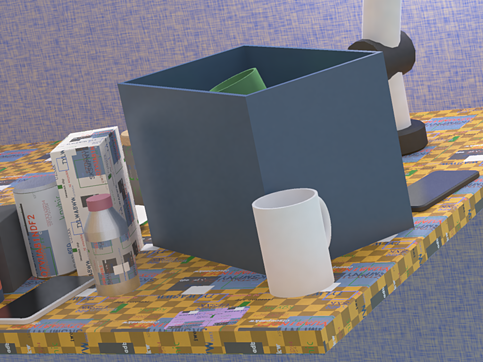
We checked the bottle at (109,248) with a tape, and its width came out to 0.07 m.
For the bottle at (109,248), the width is 0.07 m.
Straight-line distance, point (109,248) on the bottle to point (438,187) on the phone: 0.59 m.
